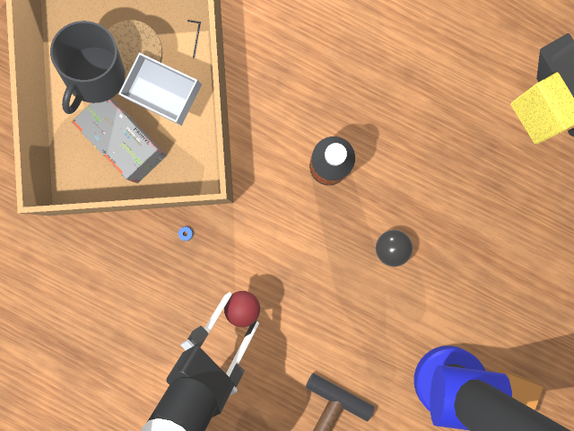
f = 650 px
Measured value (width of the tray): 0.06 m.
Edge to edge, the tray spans 0.06 m.
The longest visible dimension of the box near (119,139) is 0.11 m.
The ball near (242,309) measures 0.04 m across.
